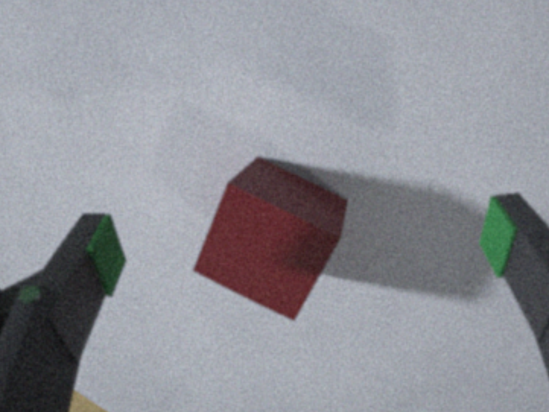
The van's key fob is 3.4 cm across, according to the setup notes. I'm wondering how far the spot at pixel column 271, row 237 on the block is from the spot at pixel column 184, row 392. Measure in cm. 12.2 cm.
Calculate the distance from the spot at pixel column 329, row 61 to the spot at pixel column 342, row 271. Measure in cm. 7.6 cm.
